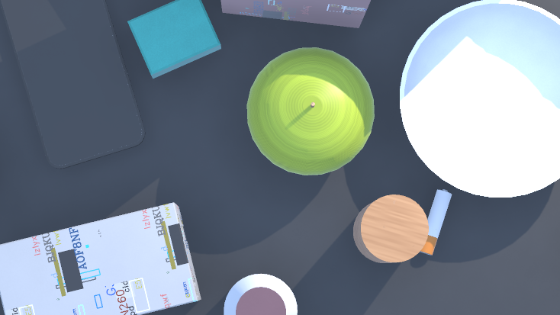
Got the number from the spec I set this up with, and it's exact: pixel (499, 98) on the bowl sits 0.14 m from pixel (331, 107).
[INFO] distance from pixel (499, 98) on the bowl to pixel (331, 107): 0.14 m
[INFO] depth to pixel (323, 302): 1.154 m
